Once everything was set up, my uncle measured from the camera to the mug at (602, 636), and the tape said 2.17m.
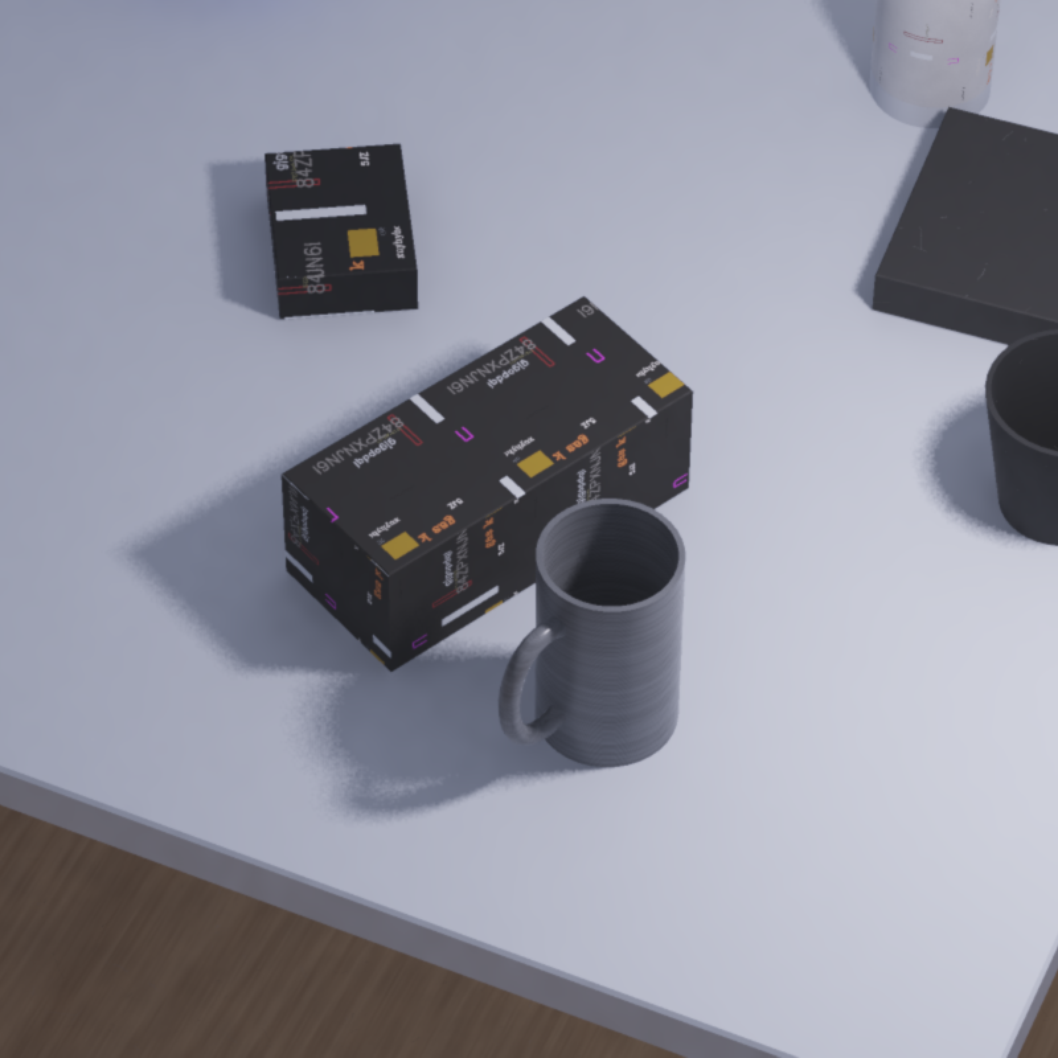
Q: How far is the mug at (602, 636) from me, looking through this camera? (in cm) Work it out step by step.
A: Distance from the camera ≈ 217.0 cm, as given
So the depth is 217.0 cm.
